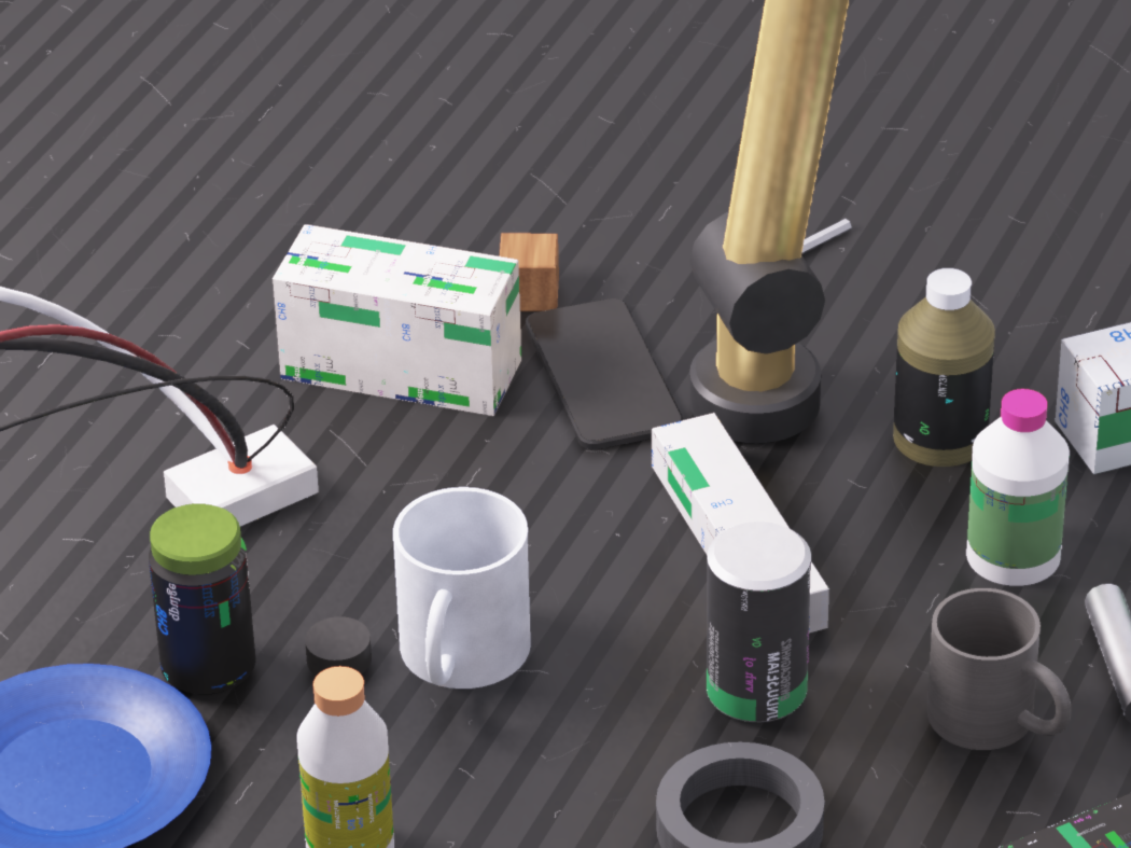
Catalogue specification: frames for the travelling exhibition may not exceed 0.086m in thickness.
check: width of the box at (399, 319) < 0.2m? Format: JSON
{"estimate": true}
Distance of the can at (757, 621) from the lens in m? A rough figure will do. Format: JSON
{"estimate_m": 2.5}
